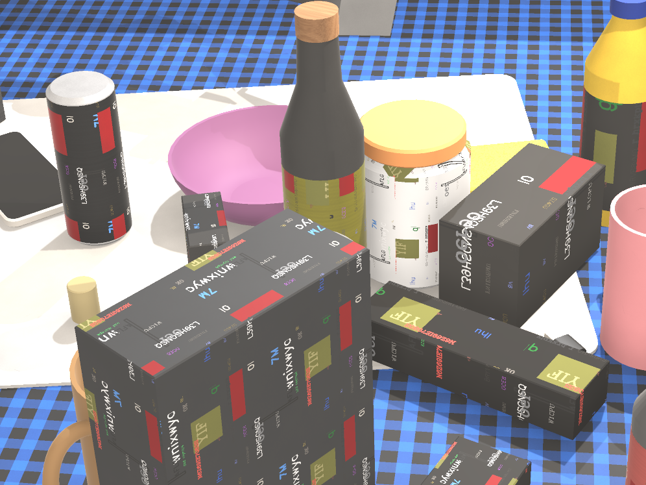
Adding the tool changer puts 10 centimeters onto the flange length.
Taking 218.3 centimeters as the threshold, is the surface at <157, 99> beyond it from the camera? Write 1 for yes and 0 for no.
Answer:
0
